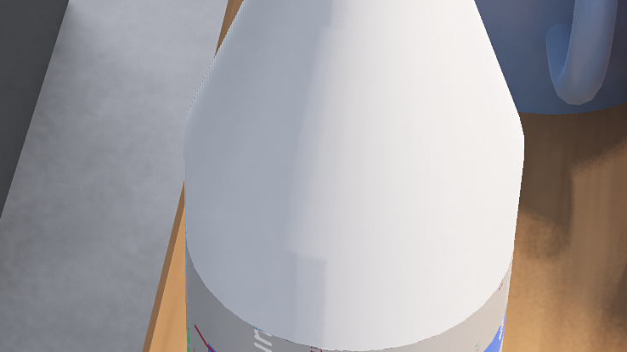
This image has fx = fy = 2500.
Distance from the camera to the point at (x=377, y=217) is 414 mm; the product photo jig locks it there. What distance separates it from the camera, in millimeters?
414 mm

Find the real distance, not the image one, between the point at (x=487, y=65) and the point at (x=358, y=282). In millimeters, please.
42 mm

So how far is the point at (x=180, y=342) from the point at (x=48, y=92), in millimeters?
1308 mm

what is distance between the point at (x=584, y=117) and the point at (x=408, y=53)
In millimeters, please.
246 mm

